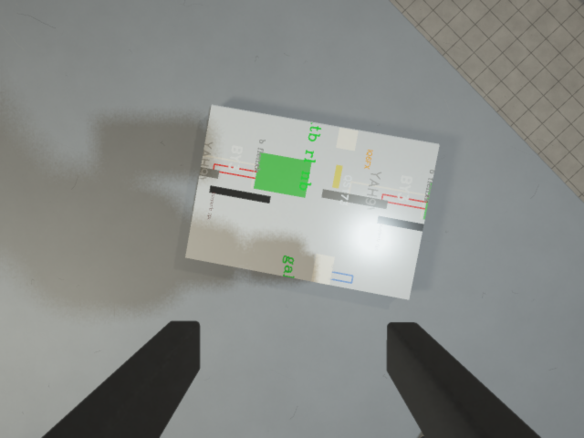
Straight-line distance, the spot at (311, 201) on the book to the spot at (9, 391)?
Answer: about 13 inches
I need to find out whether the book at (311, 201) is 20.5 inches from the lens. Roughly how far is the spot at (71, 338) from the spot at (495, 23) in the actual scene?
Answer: about 47.3 inches
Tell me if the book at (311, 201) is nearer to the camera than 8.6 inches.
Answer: no
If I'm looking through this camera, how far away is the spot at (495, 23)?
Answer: about 36.8 inches
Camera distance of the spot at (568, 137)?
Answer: about 36.9 inches
